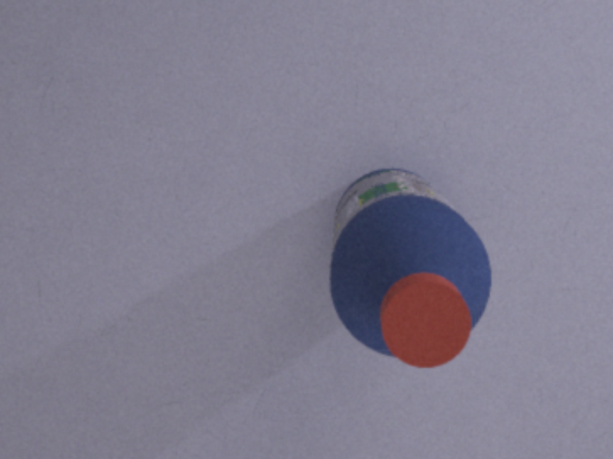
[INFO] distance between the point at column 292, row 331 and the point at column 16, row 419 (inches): 7
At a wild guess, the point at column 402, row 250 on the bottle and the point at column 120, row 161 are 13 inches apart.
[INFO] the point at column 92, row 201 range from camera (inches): 17.9
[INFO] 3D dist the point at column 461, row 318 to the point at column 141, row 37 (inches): 10.8
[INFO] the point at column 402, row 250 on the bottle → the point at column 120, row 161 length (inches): 8.9
